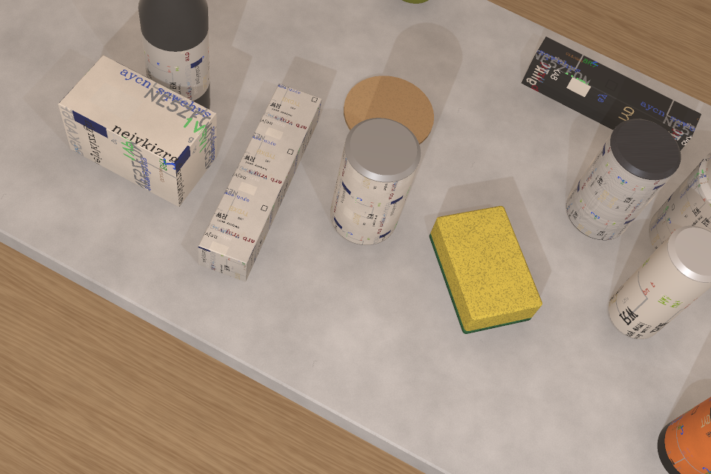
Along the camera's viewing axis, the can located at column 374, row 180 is 712 millimetres out.
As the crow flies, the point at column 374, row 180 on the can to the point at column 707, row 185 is 304 millimetres.
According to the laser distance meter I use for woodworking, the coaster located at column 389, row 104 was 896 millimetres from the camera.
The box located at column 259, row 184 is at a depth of 787 millimetres.
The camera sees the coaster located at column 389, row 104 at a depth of 896 millimetres.
